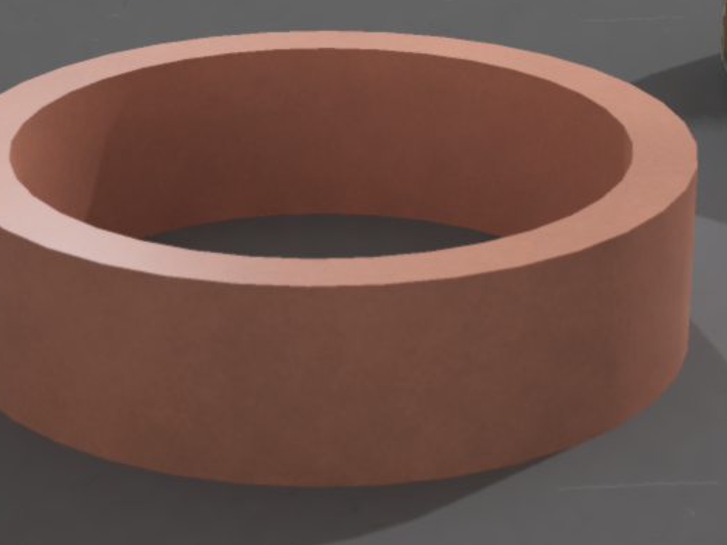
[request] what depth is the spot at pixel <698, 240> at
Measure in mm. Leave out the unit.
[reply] 365
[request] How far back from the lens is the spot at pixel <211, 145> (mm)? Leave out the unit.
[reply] 367
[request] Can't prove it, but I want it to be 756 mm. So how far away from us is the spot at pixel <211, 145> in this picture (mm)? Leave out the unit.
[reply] 367
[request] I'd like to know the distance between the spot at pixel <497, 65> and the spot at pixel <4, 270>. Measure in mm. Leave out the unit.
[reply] 83
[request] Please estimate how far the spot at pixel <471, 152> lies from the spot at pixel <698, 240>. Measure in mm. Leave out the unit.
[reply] 33
